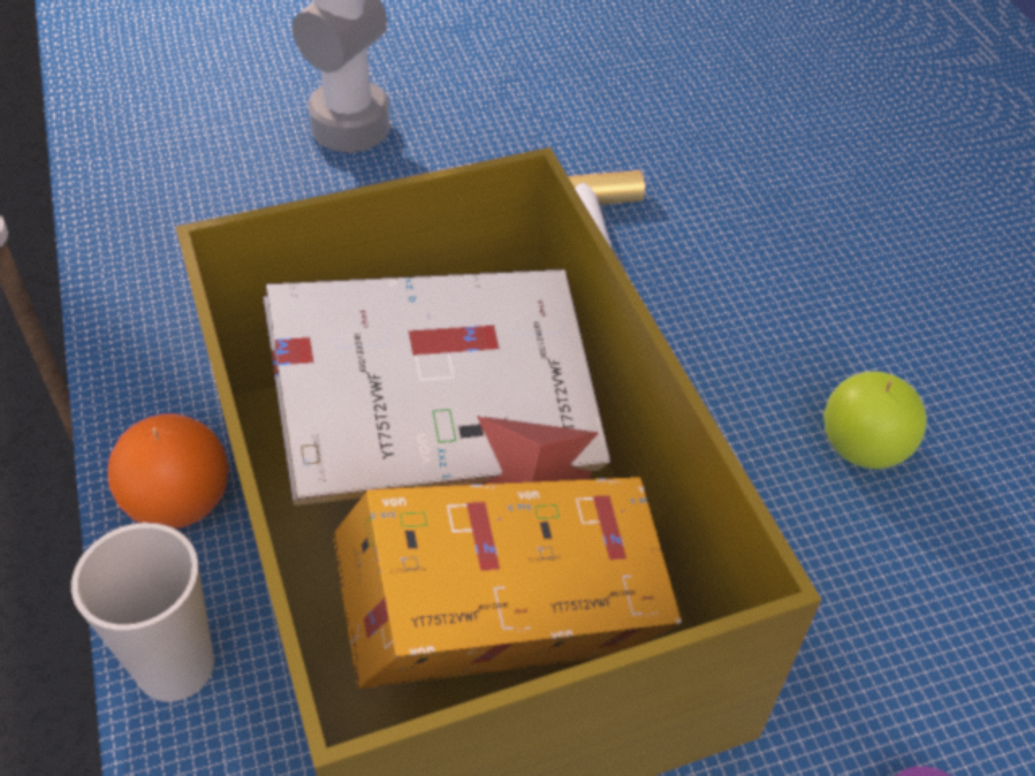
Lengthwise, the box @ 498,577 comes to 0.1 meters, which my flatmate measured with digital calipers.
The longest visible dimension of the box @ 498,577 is 0.1 meters.
